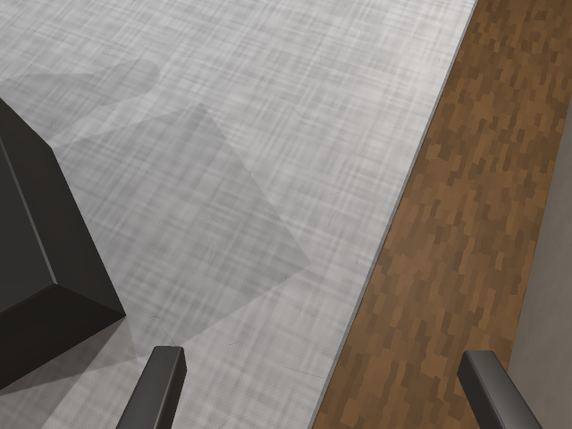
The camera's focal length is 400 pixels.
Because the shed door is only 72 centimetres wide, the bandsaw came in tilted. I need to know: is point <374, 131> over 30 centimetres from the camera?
no
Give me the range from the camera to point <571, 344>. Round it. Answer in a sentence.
The depth of point <571, 344> is 60 centimetres.
